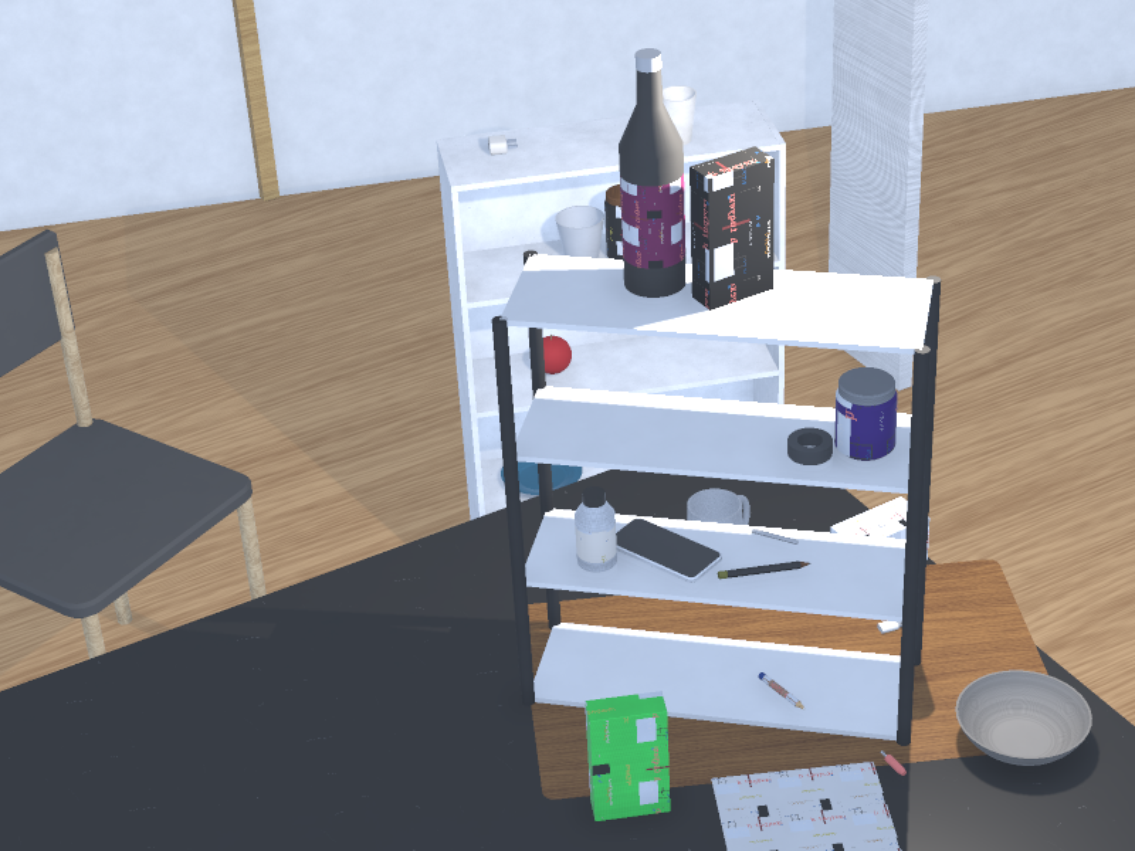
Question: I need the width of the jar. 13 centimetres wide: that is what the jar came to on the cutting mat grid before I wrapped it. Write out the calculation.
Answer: Actual size ≈ 13.0 cm (from the question)
Answer: 13.0 cm
